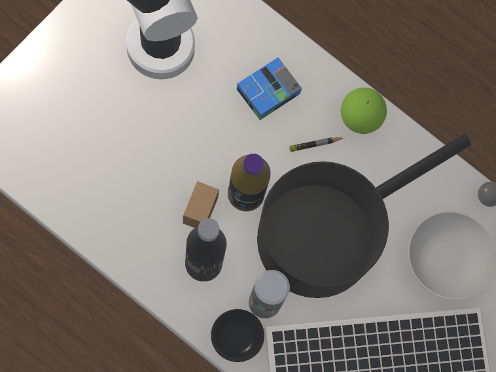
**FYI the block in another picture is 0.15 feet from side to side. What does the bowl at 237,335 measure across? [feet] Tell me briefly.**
0.3 feet wide.

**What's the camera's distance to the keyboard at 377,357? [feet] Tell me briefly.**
Close to 5.6 feet.

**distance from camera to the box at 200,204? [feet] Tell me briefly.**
About 5.6 feet from the camera.

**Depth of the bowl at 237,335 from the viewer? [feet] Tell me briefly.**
Close to 5.6 feet.

